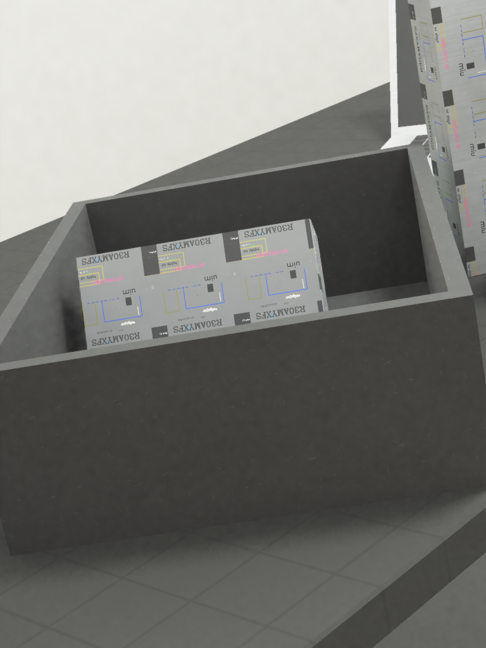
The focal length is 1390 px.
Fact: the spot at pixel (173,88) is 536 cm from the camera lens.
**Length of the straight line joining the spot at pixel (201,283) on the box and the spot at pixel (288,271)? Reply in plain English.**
I get 8.7 cm.

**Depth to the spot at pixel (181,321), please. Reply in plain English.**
The camera is 136.8 cm from the spot at pixel (181,321).

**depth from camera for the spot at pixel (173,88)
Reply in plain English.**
The camera is 536 cm from the spot at pixel (173,88).

